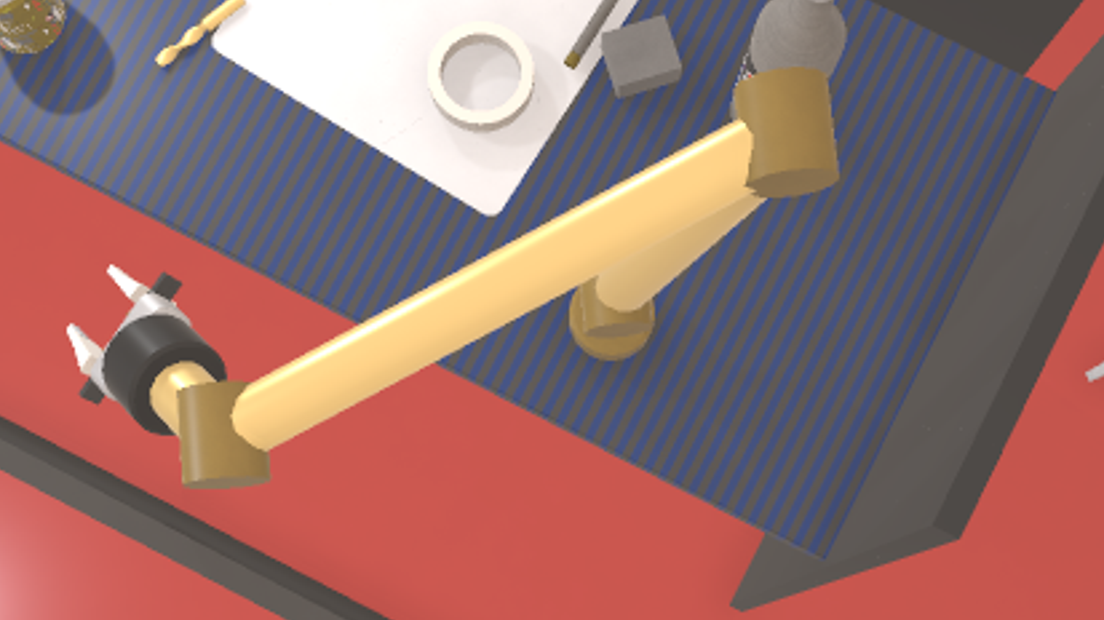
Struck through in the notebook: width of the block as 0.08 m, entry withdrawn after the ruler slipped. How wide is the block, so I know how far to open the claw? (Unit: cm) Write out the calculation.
Depth ≈ 151.7 cm
Opposite edges: (608, 67), (673, 45)
Size in the image = √((673 − 608)² + (67 − 45)²) = 69 px
Focal length ≈ 1630 px
Physical size = depth × size in the image / focal length = 151.7 × 69 / 1630 = 6.4 cm
